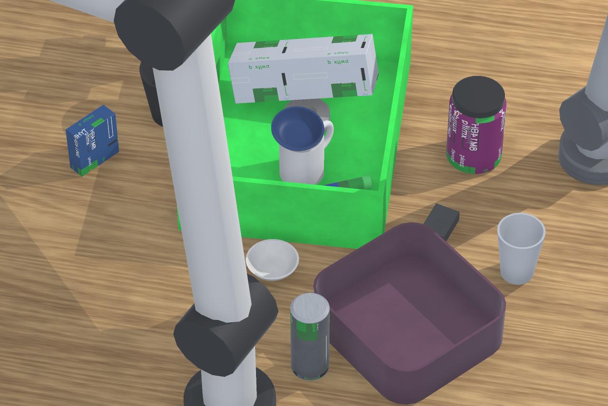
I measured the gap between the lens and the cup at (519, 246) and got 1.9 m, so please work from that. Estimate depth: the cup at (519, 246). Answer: 1.9 m
